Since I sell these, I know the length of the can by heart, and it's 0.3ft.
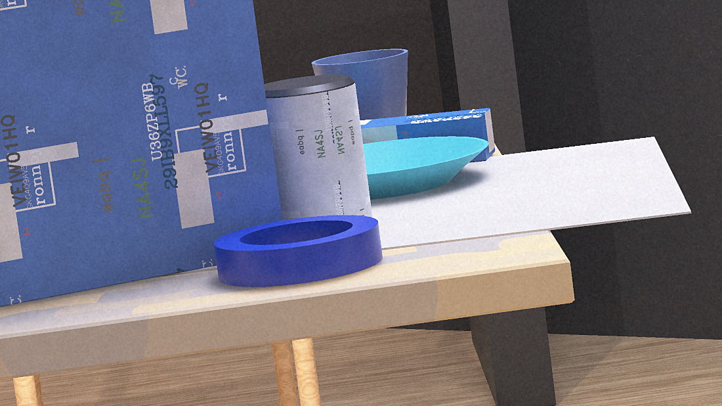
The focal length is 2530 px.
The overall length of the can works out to 0.3ft.
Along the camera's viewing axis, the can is 5.2ft out.
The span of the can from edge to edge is 0.2ft.
